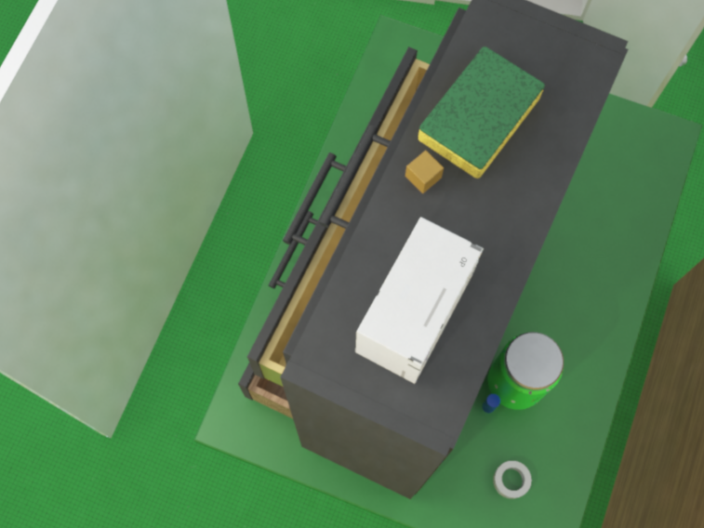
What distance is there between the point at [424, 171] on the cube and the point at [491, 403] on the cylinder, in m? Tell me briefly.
Somewhere around 0.501m.
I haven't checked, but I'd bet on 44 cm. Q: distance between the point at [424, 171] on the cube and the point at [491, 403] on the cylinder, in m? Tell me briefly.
About 0.501m, straight-line.
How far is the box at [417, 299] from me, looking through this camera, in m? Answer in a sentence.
That's 0.834m.
